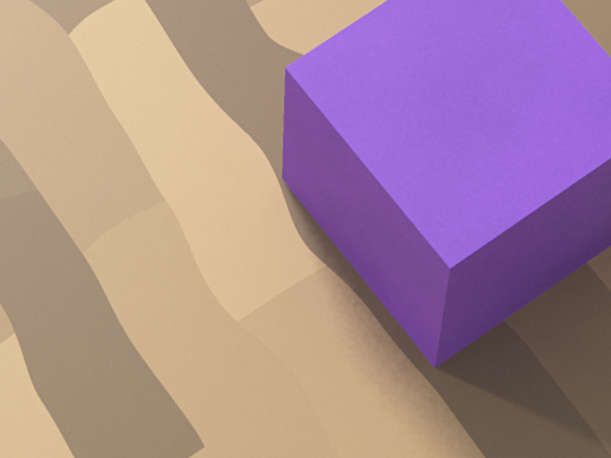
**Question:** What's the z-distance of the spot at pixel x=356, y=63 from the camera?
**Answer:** 58.6 cm

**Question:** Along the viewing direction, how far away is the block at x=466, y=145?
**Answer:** 58 cm

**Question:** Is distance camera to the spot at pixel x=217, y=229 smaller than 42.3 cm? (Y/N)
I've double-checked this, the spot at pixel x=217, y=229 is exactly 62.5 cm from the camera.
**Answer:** N

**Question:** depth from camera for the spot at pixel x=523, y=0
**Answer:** 59.1 cm

